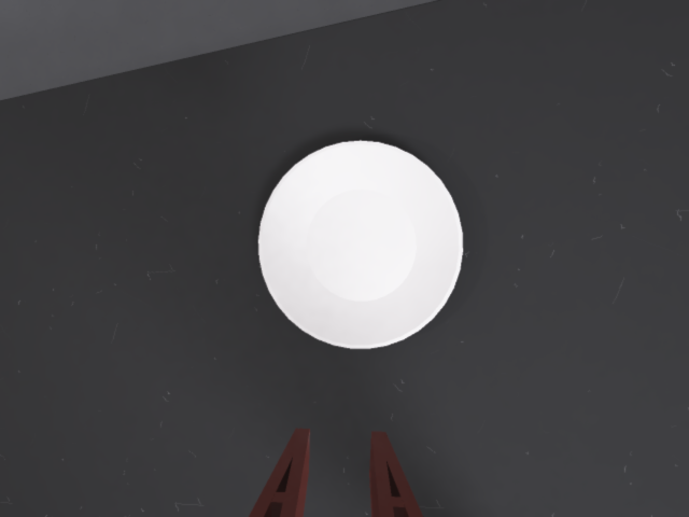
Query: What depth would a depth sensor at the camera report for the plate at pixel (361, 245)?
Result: 41.8 cm.
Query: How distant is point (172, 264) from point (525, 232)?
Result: 34.4 cm.
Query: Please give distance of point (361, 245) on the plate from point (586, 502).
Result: 29.7 cm.
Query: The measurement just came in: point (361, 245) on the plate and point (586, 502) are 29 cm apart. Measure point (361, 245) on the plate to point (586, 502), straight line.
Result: 29 cm.
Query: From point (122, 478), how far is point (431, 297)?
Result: 38 cm.
